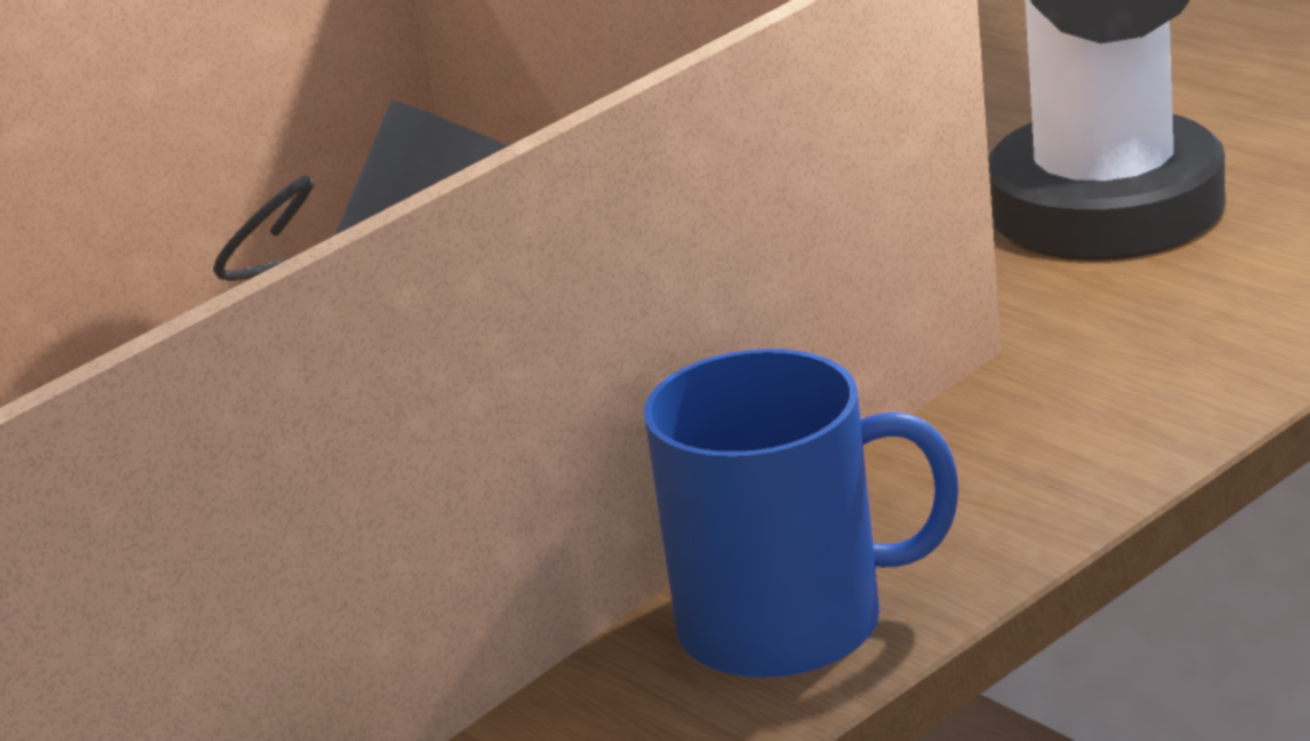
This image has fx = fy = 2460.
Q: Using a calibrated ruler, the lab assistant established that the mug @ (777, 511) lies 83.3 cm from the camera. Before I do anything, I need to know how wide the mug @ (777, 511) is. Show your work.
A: Distance ≈ 83.3 cm (your figure)
Endpoints: (662, 528), (957, 484)
Apparent size = √((957 − 662)² + (528 − 484)²) = 298 px
Real size = distance × apparent size / focal length = 83.3 × 298 / 2460 = 10.1 cm
